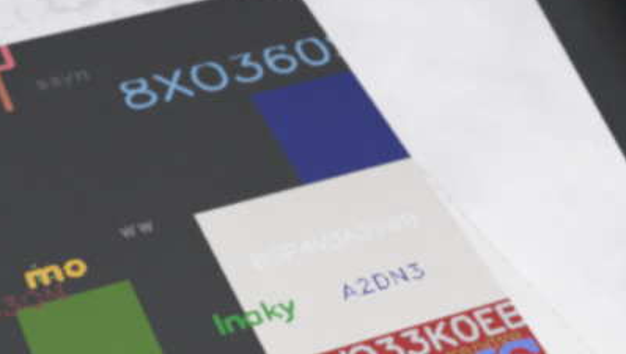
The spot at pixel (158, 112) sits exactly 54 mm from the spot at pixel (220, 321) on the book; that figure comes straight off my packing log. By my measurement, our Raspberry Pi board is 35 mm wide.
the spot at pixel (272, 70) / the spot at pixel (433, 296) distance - 65 mm
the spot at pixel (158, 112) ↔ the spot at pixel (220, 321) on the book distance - 54 mm
